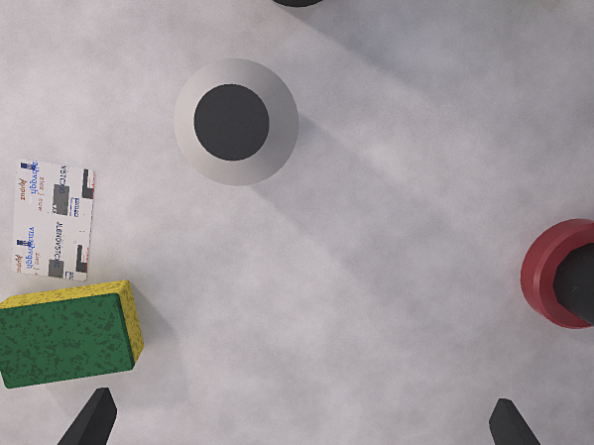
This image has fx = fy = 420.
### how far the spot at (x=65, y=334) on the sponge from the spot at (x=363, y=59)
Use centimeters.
28.8 centimeters.

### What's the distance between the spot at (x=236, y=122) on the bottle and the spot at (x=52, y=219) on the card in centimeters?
21.4 centimeters.

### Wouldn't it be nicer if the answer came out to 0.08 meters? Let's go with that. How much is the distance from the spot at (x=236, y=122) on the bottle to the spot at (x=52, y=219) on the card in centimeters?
21.4 centimeters.

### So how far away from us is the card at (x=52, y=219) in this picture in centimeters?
31.1 centimeters.

